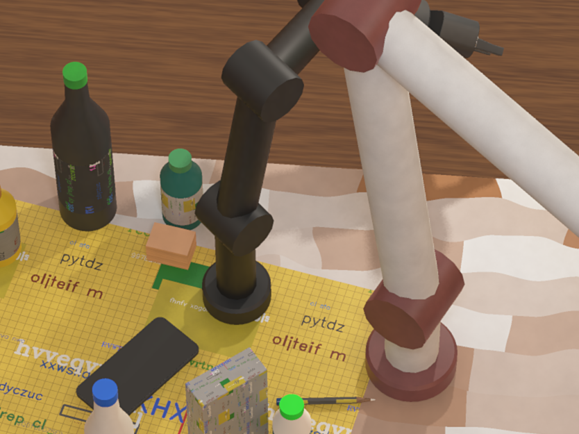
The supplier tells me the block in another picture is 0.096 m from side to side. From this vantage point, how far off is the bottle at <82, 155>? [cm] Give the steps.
True span ≈ 7.4 cm
Edges: (53, 149), (111, 143)
Apparent span = √((111 - 53)² + (149 - 143)²) = 58 px
Focal length ≈ 3340 px
Depth = focal length · true span / apparent span = 3340 · 7.4 / 58 = 426.1 cm
